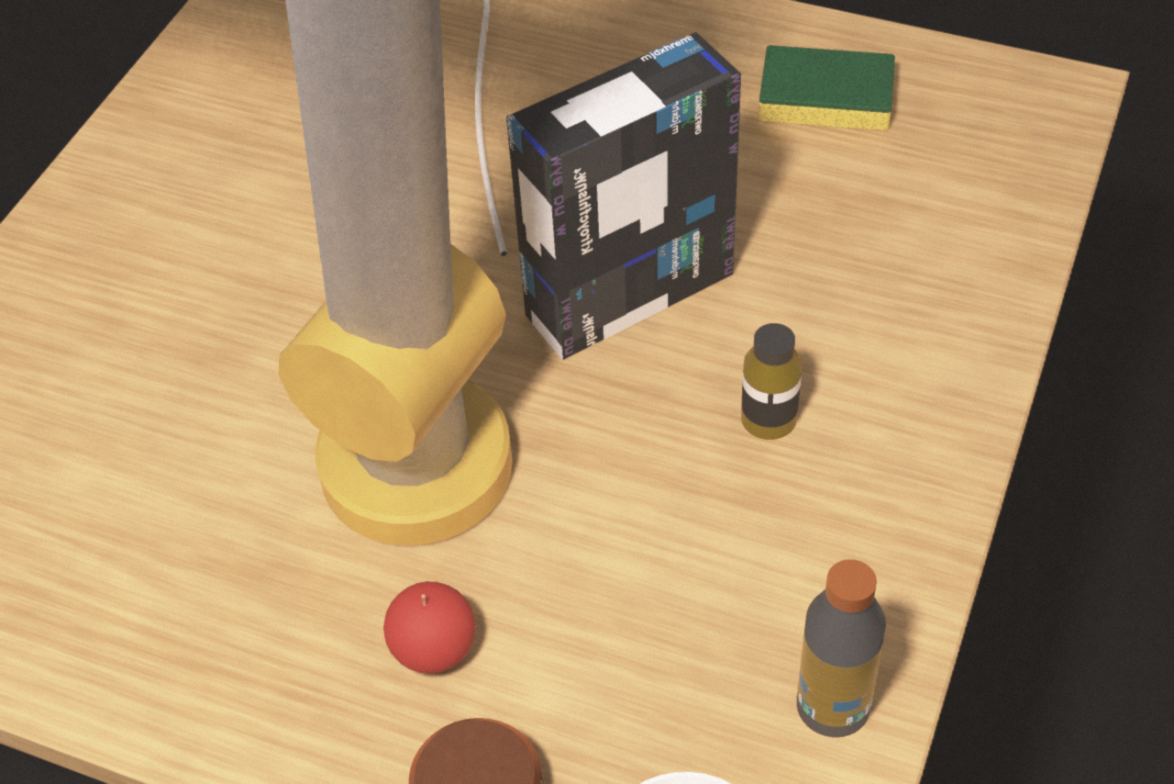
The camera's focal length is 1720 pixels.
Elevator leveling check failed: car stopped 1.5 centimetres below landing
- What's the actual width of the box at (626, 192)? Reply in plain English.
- Edge to edge, the box at (626, 192) spans 18 centimetres.
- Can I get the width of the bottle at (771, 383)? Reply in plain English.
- The width of the bottle at (771, 383) is 4 centimetres.
